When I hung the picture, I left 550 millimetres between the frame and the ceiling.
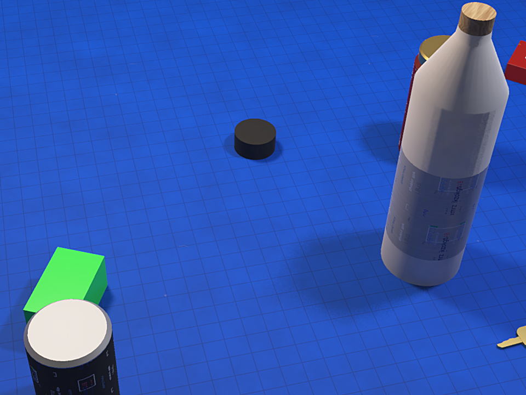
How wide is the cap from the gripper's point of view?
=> 50 millimetres
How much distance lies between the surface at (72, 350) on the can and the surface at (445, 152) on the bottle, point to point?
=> 381 millimetres
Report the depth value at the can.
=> 732 millimetres
